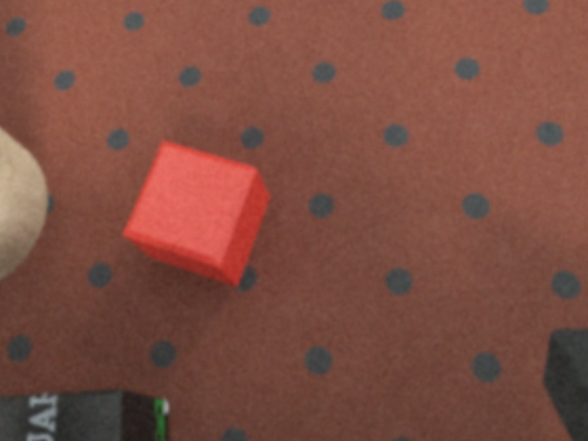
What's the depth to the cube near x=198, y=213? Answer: Approx. 0.137 m
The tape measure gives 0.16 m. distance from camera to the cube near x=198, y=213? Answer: 0.16 m
